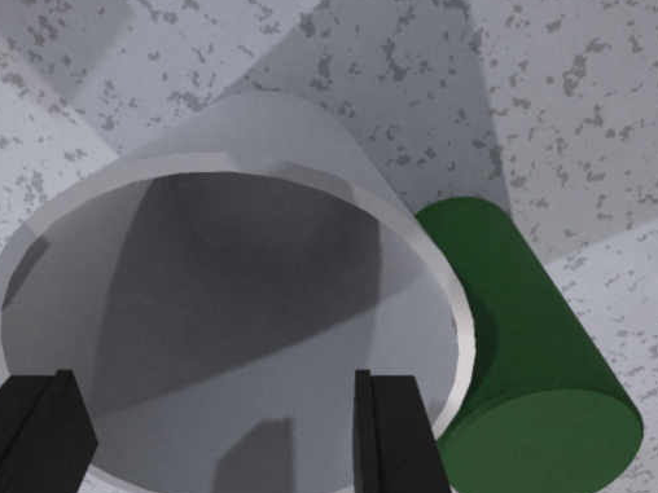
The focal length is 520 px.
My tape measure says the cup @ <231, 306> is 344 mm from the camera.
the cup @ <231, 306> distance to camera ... 344 mm.
